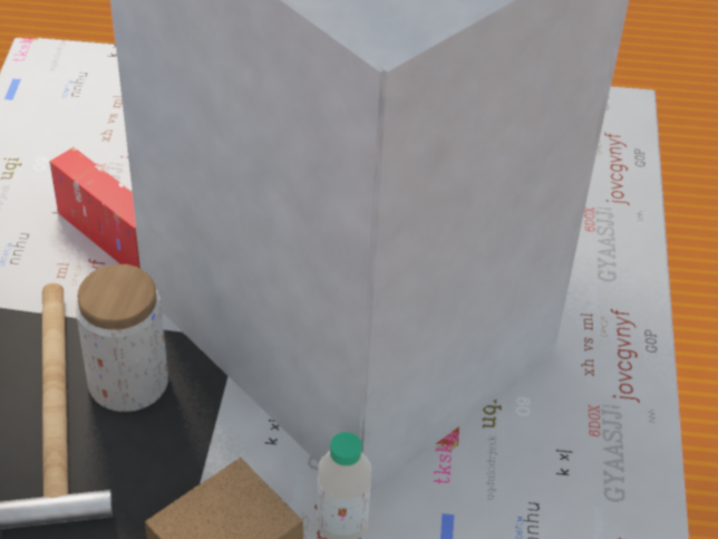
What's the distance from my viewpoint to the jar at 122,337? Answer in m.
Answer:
about 1.42 m
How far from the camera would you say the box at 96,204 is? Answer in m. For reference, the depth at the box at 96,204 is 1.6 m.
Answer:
1.6 m
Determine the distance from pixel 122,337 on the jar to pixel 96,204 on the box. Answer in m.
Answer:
about 0.25 m
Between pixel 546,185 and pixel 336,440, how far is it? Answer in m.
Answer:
about 0.31 m
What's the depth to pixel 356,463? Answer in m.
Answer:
about 1.33 m
